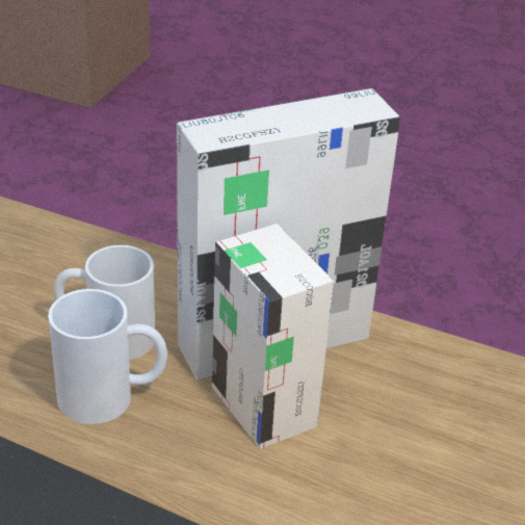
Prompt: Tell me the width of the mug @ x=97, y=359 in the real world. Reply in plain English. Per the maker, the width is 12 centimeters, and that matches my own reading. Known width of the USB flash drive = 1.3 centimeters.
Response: From what you told me, 12 centimeters.

